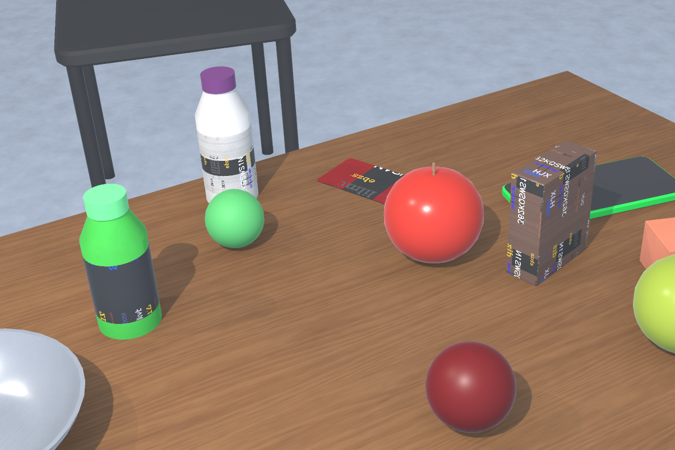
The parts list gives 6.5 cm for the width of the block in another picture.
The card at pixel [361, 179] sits 89.9 cm from the camera.
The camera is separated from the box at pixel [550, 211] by 71.5 cm.
